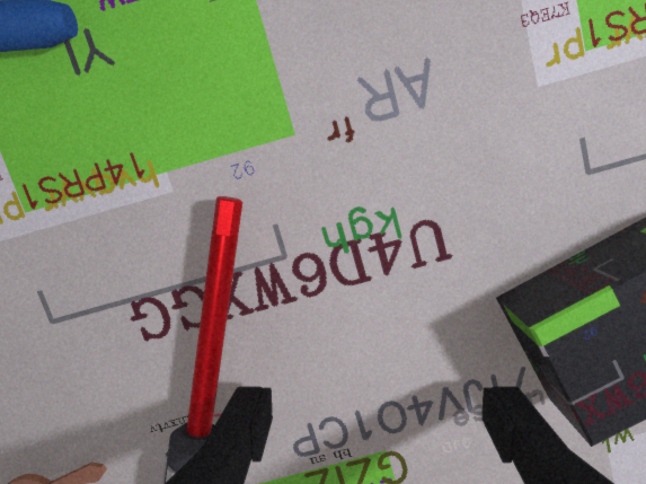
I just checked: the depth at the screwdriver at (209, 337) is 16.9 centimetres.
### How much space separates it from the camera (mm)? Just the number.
169

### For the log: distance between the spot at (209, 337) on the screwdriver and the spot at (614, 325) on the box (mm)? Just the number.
130

